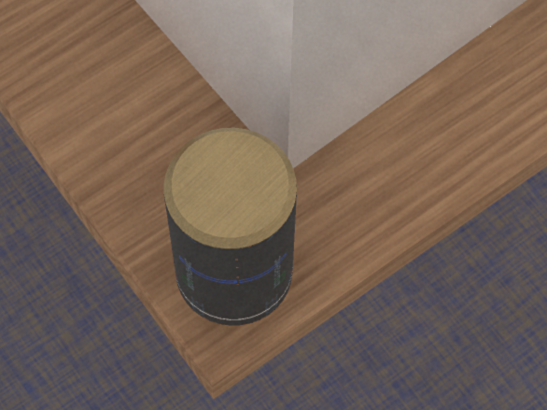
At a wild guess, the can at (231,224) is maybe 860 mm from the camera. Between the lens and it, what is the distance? Along the camera's viewing axis, the can at (231,224) is 730 mm out.
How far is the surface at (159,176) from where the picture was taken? Seen from the camera, the surface at (159,176) lies at a depth of 875 mm.
